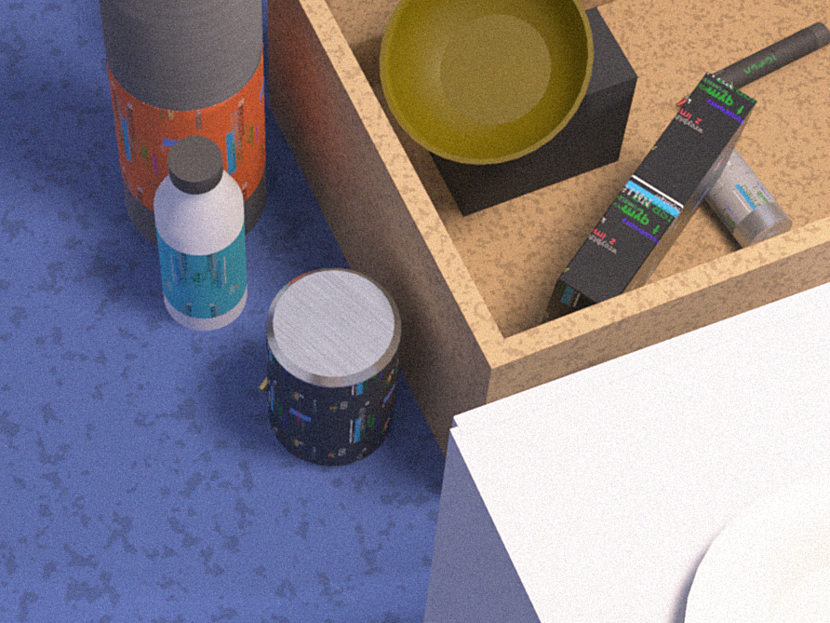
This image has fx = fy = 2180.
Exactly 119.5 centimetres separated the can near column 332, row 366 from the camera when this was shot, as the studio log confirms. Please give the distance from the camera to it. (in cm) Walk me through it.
Depth ~ 119.5 cm, as given
Answer: 119.5 cm
